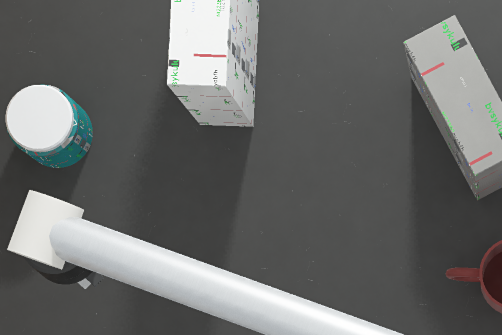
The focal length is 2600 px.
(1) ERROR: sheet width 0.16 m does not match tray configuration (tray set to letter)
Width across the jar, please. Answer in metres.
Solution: 0.07 m
